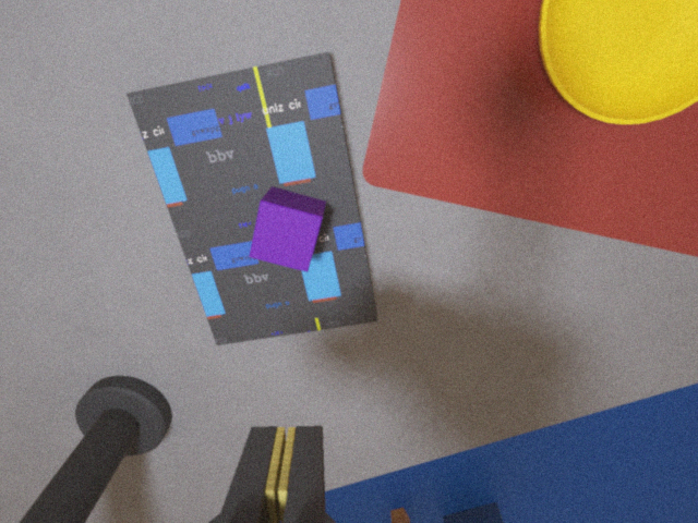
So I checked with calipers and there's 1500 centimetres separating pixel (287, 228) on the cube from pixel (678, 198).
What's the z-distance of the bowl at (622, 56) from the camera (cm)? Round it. 31 centimetres
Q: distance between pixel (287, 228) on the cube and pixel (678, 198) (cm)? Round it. 1500 centimetres can't be right. It looks like about 32 centimetres.
